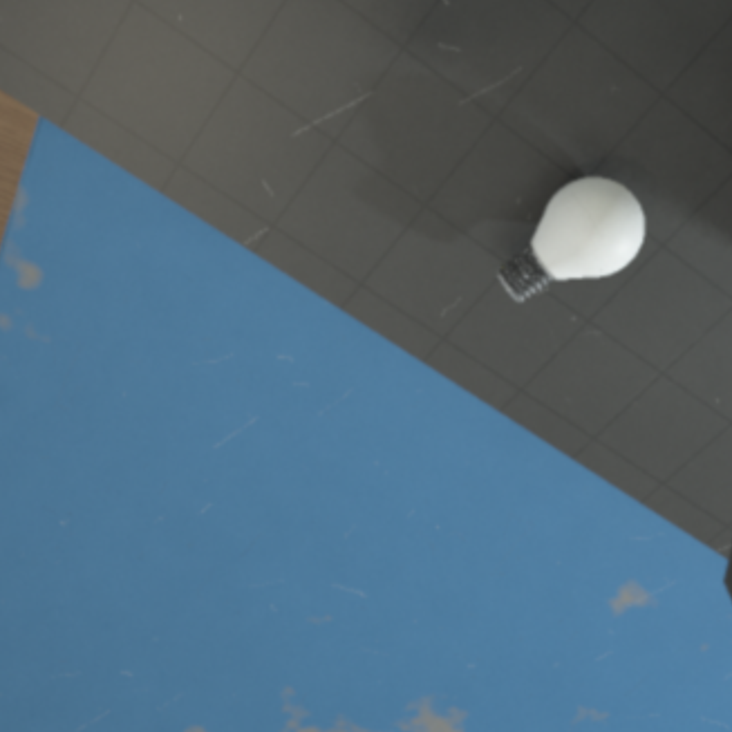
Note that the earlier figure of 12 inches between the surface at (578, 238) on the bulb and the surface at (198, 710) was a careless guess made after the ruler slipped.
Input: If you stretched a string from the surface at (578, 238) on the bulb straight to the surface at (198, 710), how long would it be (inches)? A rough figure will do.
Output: 11
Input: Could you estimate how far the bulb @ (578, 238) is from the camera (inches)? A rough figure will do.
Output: 9
